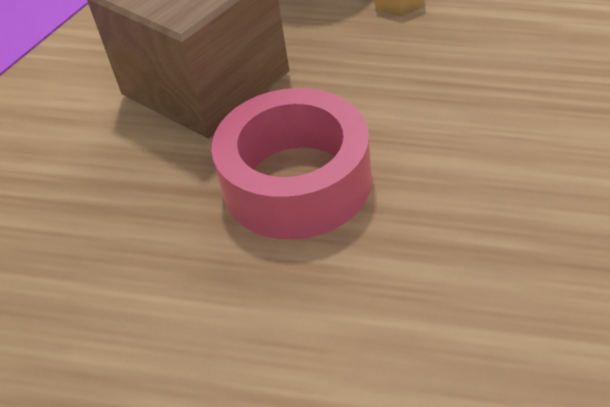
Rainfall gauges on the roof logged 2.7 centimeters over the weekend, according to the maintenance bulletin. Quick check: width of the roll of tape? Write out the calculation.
Depth ≈ 23.7 cm
Endpoints: (216, 169), (370, 158)
Size in the image = sqrt((370 - 216)^2 + (169 - 158)^2) = 154 px
Focal length ≈ 810 px
Physical size = depth * size in the image / focal length = 23.7 * 154 / 810 = 4.5 cm
